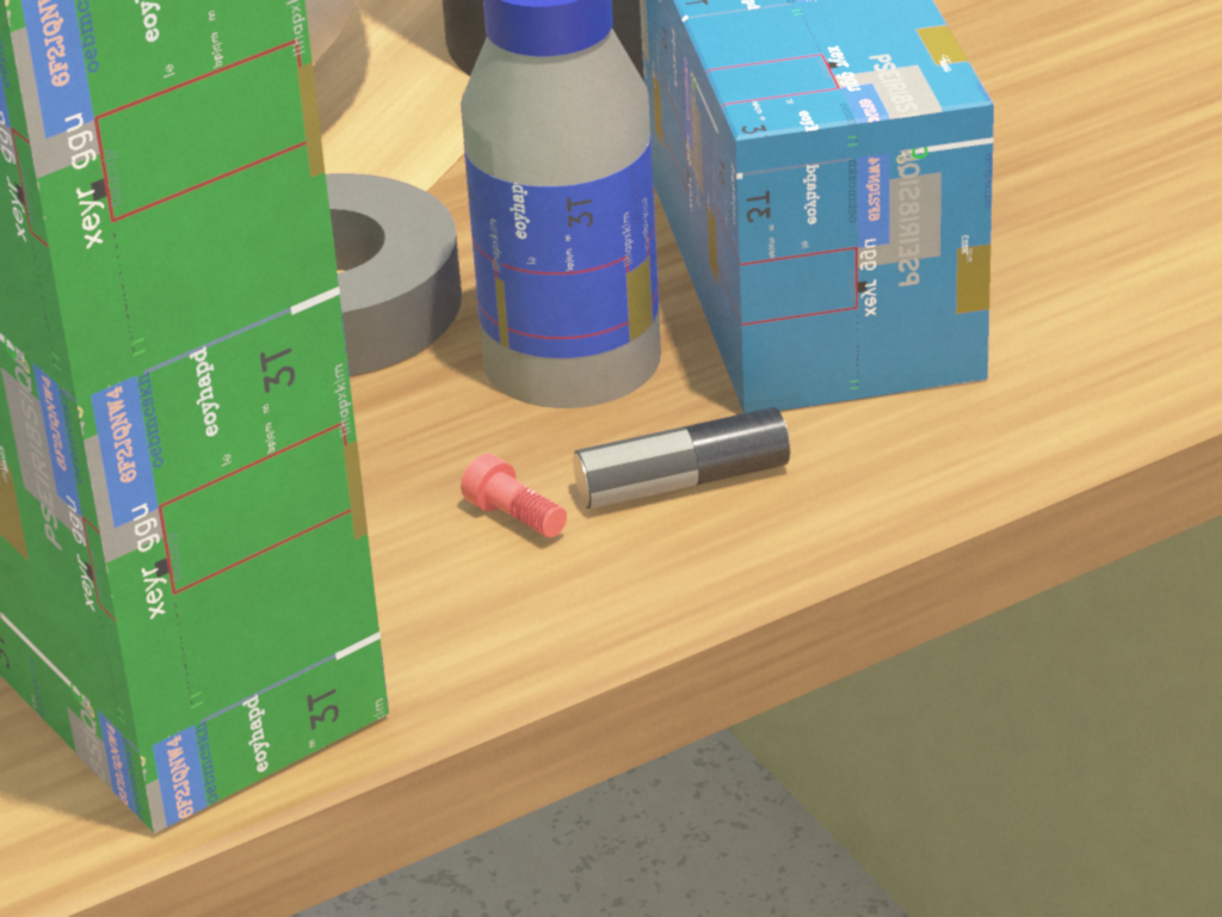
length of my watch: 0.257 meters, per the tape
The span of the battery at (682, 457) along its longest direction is 0.052 meters.
